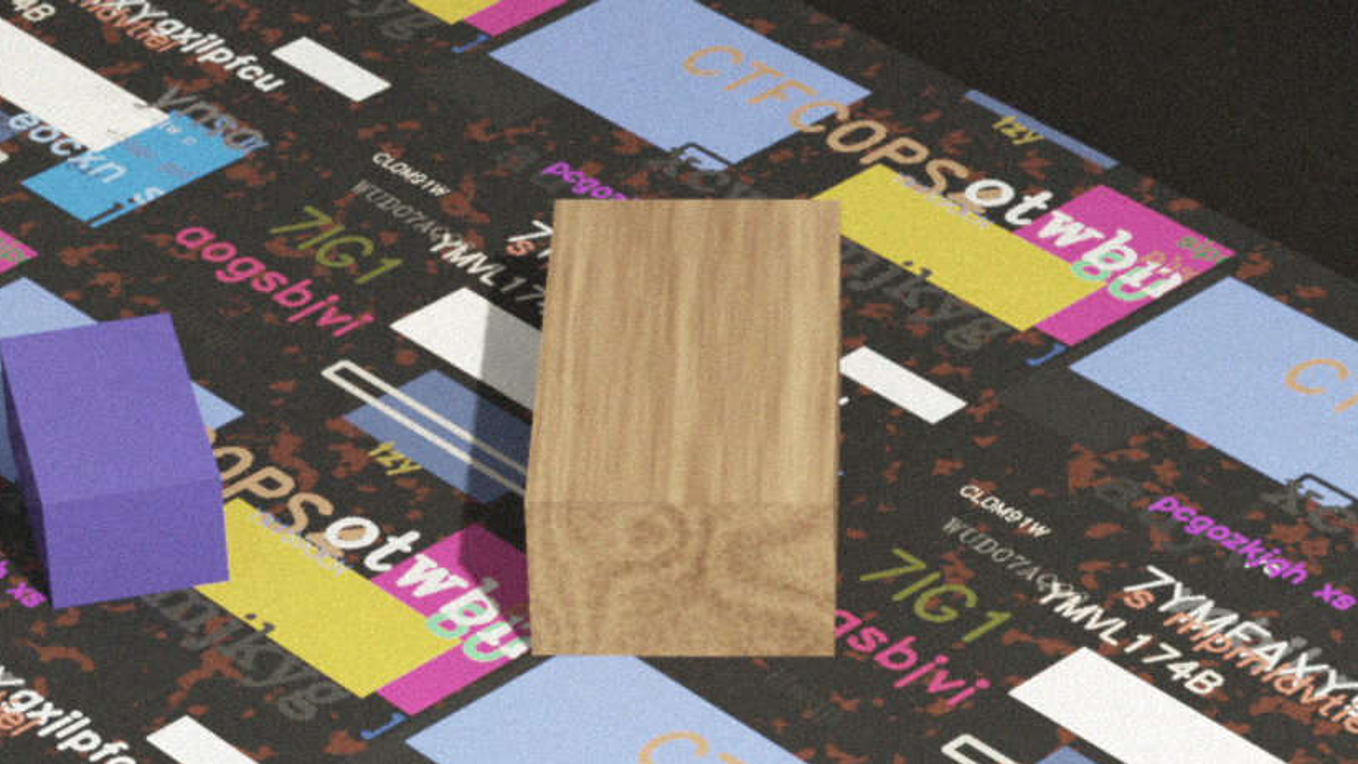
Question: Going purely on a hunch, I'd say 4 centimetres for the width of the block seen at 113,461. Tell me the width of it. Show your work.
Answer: Distance from the camera ≈ 112.5 cm
Edge pixels: (19, 474), (210, 444)
Apparent size = sqrt((210 - 19)^2 + (474 - 444)^2) = 193 px
Focal length ≈ 5590 px
Actual size = distance from the camera * apparent size / focal length = 112.5 * 193 / 5590 = 3.9 cm
